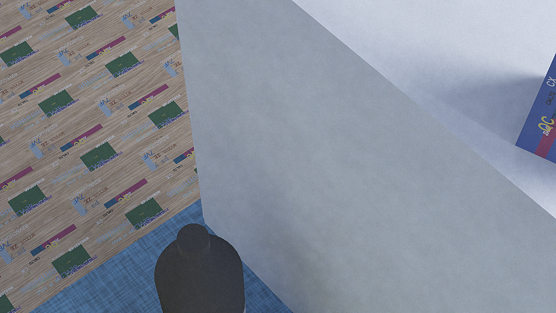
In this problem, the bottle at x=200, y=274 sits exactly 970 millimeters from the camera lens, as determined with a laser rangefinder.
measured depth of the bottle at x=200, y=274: 970 millimeters
